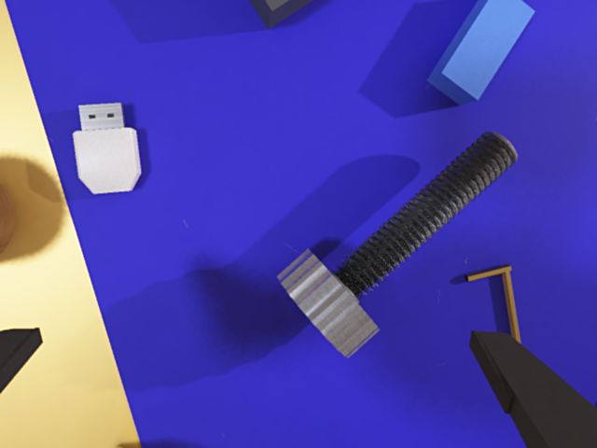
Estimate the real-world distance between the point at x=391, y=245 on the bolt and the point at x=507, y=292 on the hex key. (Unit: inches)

2.6 inches

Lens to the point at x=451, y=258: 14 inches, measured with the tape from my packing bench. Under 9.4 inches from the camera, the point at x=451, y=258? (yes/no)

no

